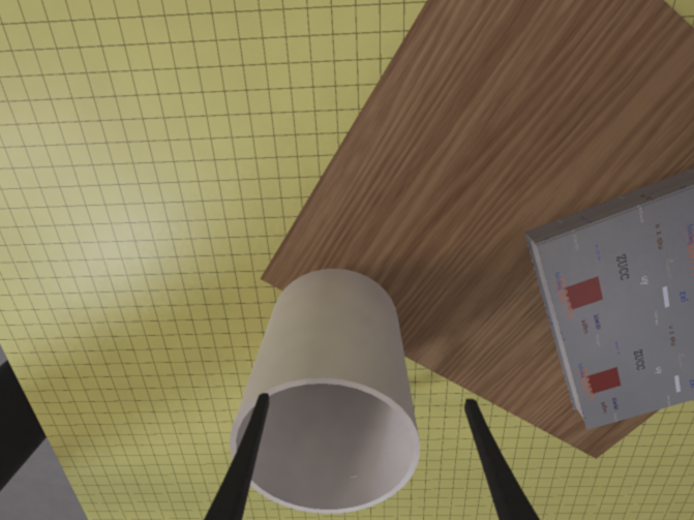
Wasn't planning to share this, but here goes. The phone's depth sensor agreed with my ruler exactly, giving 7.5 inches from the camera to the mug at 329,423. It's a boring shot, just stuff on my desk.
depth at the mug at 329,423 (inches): 7.5
